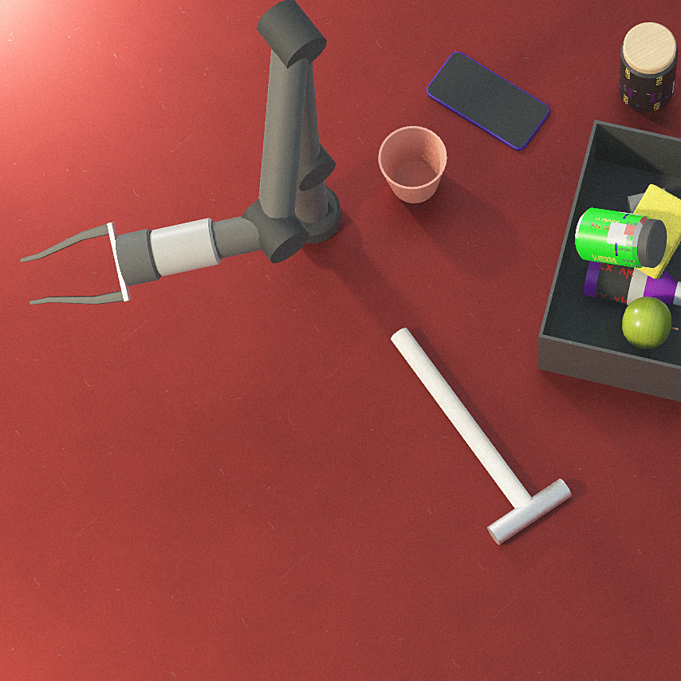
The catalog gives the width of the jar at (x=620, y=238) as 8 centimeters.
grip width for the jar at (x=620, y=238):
8 centimeters
